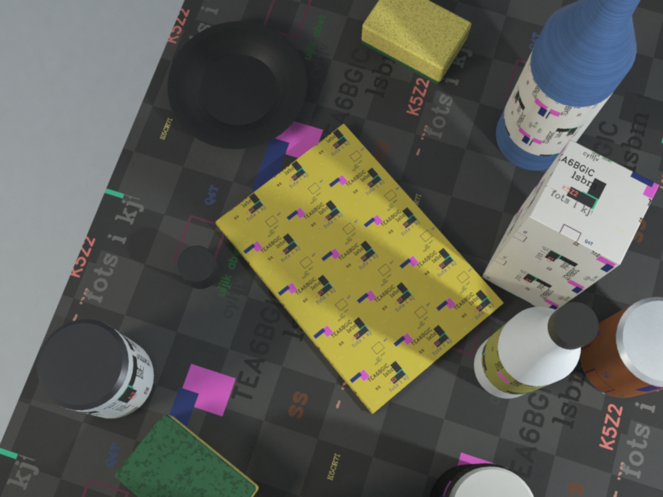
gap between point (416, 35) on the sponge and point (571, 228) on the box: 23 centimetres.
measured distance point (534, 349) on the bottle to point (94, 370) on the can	25.6 centimetres
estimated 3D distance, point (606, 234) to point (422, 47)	23 centimetres
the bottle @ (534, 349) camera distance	45.7 centimetres
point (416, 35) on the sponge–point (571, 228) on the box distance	23 centimetres
